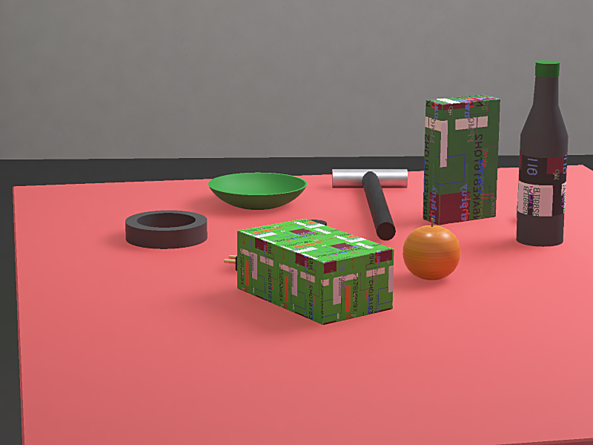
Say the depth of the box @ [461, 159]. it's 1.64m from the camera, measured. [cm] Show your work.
Distance = 164.0 cm (your figure)
There's nothing to calculate: the depth is 164.0 cm.
